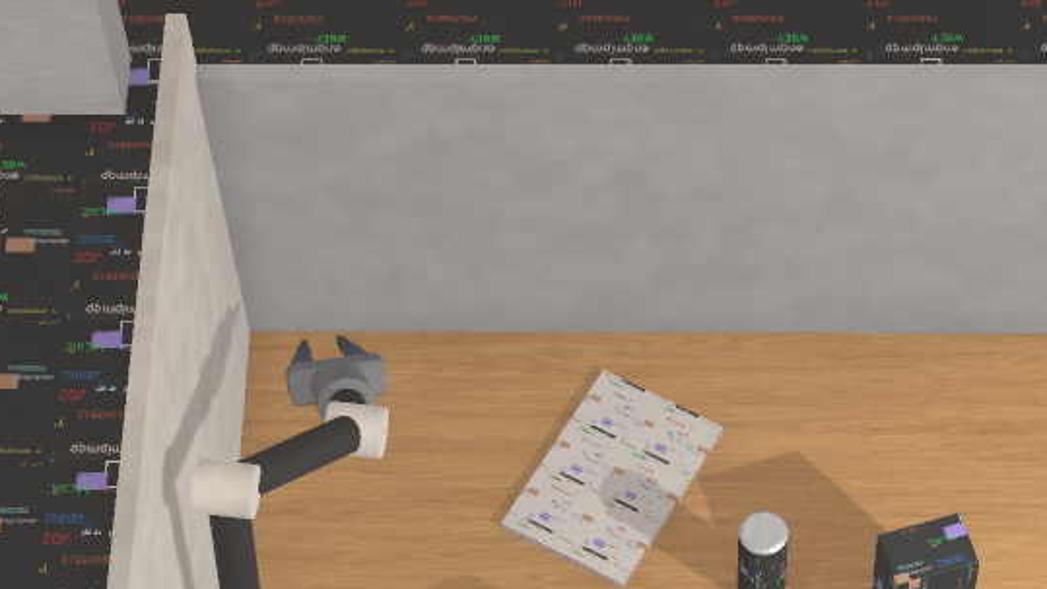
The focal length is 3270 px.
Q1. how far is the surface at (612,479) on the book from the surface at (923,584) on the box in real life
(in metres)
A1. 0.42

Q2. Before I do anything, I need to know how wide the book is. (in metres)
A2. 0.16

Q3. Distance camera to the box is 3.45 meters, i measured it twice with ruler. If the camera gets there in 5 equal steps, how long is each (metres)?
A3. 0.69

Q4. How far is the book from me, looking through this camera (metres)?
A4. 3.69

